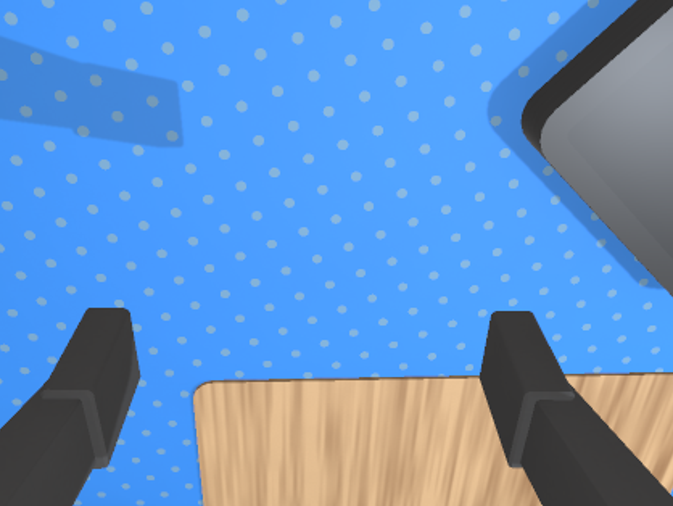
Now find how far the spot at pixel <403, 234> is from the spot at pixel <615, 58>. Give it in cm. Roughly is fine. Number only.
8

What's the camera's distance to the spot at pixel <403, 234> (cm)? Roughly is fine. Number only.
21

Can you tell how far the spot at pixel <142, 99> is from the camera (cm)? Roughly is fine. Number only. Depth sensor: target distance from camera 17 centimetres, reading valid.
17

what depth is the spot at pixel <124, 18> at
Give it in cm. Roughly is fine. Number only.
16

